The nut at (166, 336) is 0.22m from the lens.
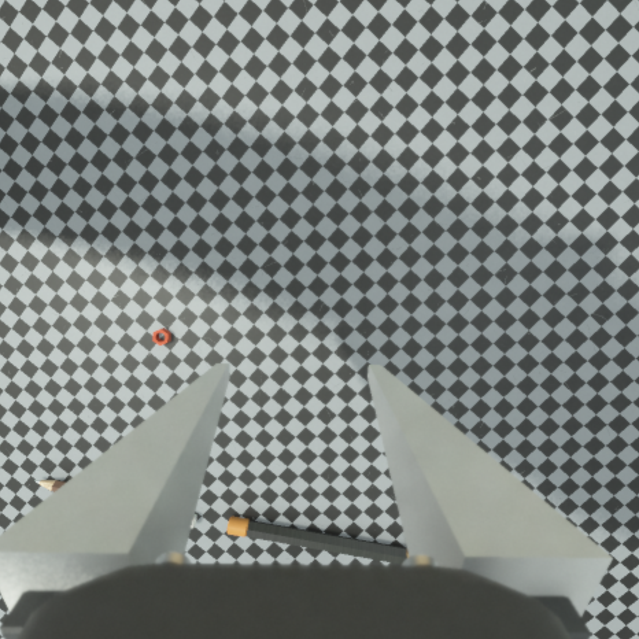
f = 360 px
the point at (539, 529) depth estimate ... 0.06m
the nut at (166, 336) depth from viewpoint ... 0.22m
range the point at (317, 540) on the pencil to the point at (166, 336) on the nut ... 0.16m
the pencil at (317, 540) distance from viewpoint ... 0.24m
